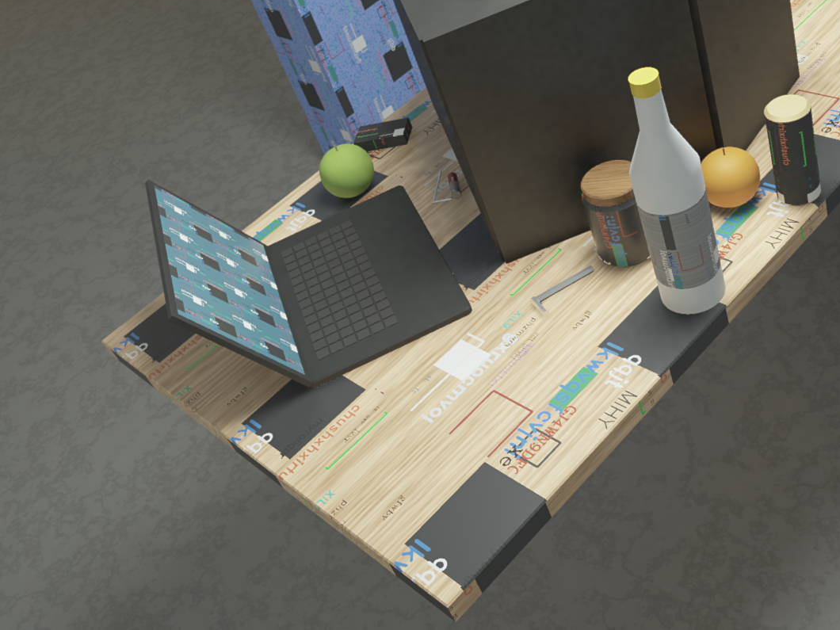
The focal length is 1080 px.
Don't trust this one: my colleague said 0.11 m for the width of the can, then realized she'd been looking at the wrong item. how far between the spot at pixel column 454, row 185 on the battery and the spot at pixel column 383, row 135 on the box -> roughly 0.21 m
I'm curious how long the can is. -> roughly 0.14 m
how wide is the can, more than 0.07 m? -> no
